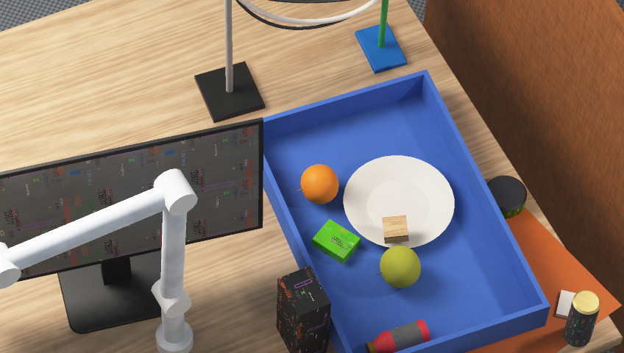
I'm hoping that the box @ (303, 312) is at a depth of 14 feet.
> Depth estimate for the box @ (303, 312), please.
I'd say 11 feet.
